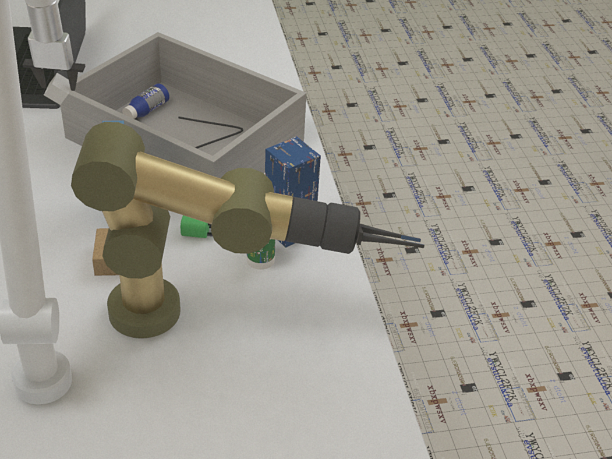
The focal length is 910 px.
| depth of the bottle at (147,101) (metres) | 1.9 |
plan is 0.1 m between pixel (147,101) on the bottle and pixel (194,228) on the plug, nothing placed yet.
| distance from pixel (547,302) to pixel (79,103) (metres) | 1.5 |
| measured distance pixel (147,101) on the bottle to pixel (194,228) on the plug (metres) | 0.4 |
